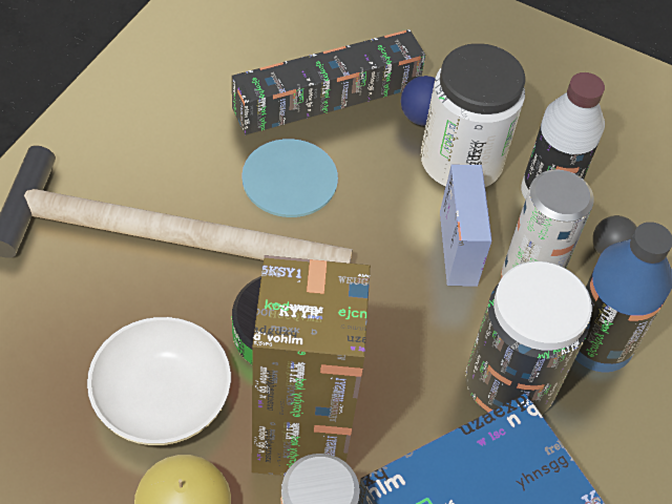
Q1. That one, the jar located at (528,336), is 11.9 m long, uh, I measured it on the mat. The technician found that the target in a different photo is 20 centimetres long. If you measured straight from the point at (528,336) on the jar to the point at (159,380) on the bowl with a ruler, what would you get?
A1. Roughly 31.4 centimetres

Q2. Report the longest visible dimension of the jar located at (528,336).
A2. I think there's been a mix-up: it looks like 11.9 centimetres, not 11.9 m.

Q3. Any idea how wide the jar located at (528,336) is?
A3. Roughly 7.6 centimetres

